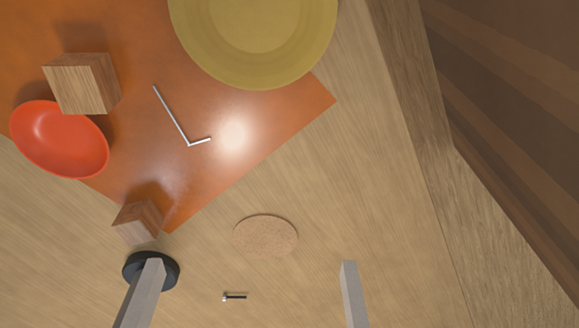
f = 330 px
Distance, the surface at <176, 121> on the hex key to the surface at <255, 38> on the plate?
139 millimeters
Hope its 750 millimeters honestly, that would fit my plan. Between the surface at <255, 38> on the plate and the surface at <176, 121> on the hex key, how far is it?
139 millimeters
